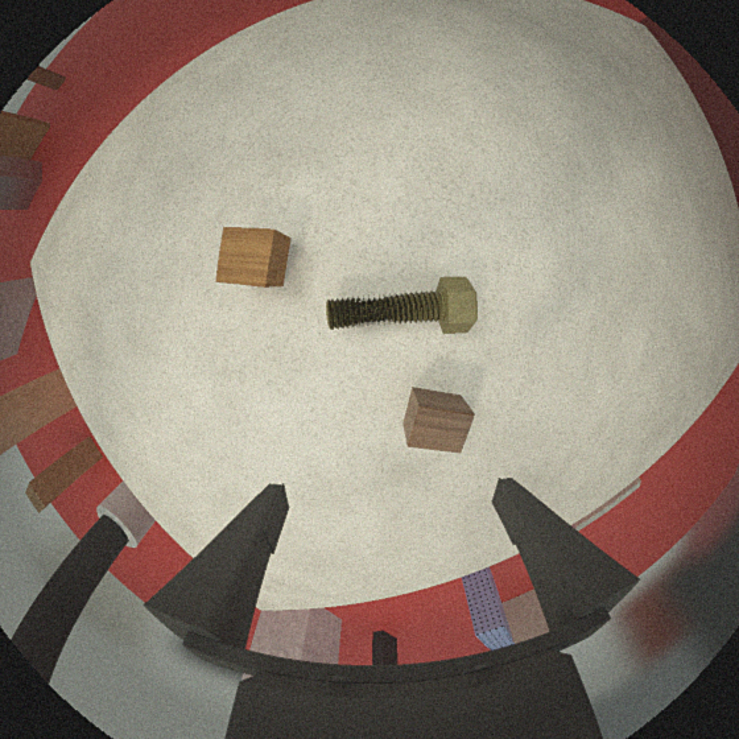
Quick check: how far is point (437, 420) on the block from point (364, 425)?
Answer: 62 millimetres
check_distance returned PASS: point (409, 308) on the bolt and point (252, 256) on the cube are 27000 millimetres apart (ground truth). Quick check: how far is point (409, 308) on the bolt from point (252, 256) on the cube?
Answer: About 96 millimetres, going by the photo. Is 27000 millimetres a typo?
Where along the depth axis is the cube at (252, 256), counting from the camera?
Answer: 140 millimetres
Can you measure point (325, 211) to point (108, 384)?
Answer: 277 millimetres
